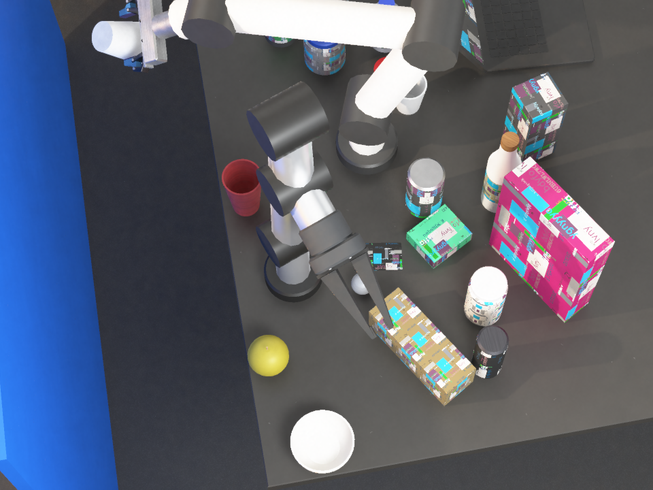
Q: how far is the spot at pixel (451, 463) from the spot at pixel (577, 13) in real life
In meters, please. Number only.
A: 1.04
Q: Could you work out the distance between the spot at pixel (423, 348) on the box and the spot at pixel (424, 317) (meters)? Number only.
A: 0.06
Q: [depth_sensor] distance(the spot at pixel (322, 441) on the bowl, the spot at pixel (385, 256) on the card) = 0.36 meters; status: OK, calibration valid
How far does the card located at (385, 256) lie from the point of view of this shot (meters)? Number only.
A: 2.51
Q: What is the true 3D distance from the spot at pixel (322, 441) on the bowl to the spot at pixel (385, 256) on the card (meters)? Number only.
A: 0.36
